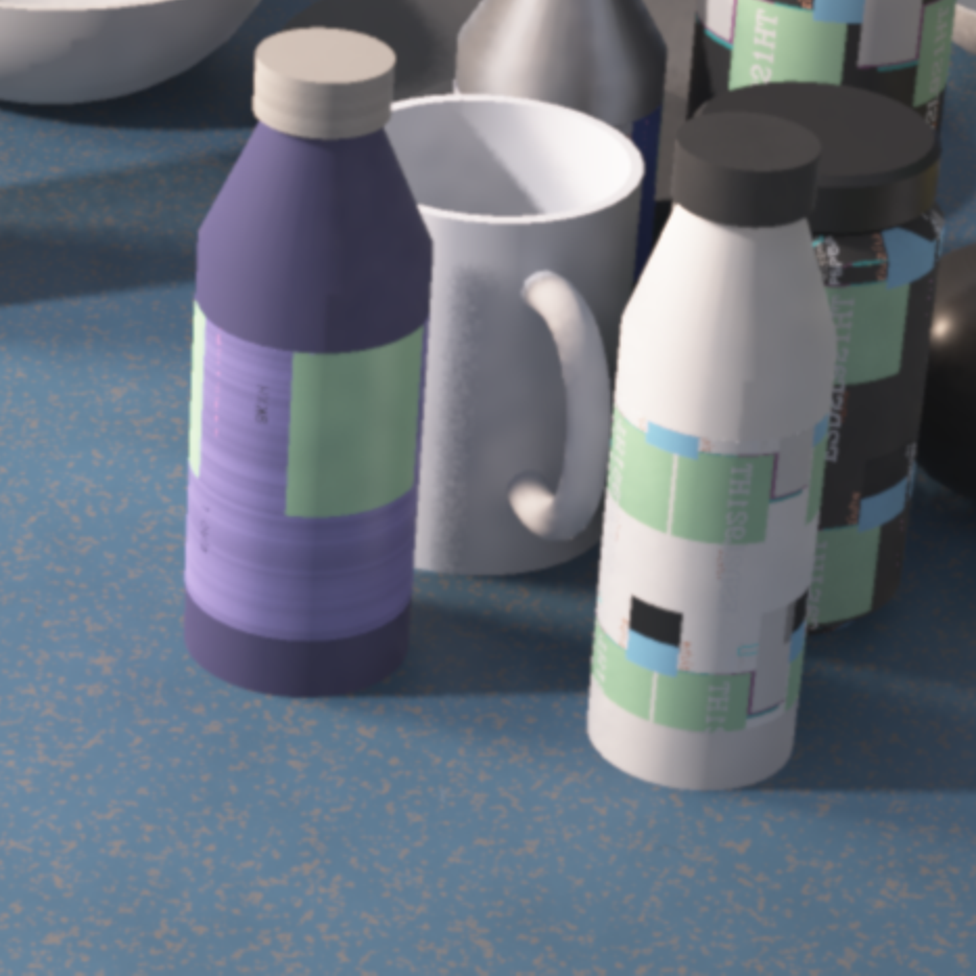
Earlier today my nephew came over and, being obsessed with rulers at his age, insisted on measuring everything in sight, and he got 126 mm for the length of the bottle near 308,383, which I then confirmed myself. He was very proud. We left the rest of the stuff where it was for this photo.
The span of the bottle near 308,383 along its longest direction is 126 mm.
